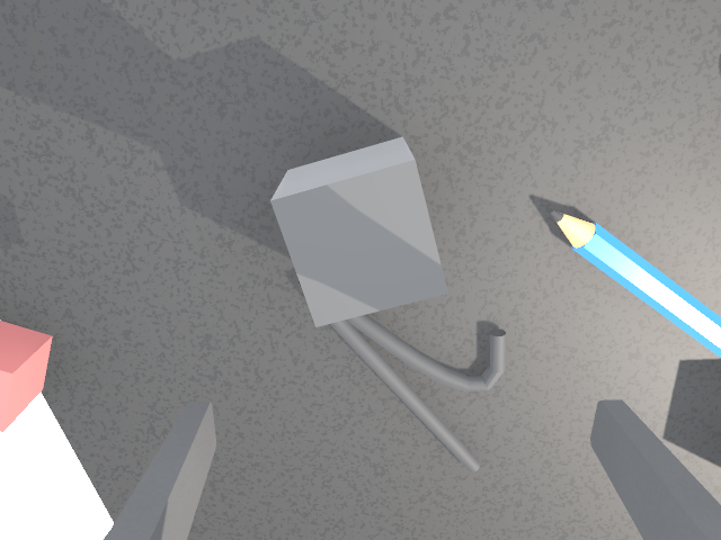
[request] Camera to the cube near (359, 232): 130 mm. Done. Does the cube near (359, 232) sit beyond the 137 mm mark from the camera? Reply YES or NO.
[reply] NO
